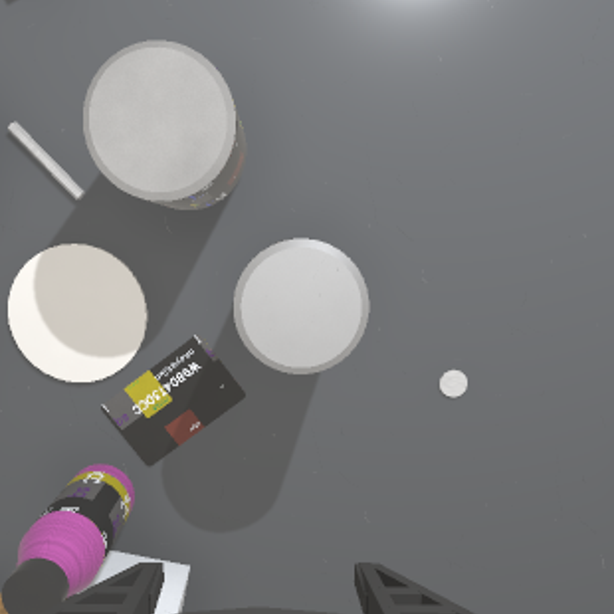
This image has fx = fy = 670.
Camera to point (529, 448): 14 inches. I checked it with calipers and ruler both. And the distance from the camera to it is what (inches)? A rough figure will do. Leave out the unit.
14
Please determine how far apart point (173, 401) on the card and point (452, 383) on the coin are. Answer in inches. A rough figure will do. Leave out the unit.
6
